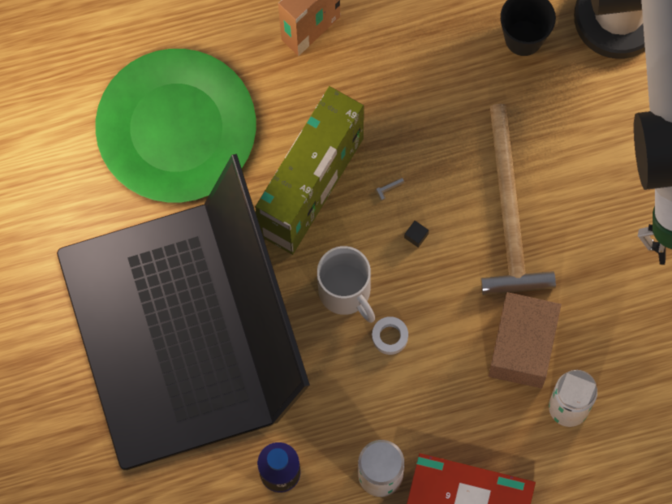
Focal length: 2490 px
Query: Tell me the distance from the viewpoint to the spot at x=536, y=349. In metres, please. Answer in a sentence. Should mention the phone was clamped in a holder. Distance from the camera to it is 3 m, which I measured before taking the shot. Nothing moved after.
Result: It's 3 m away.
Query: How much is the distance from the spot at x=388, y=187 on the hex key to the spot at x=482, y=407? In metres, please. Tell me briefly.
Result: 0.3 m
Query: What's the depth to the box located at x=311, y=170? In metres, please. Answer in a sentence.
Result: It's 2.98 m away.
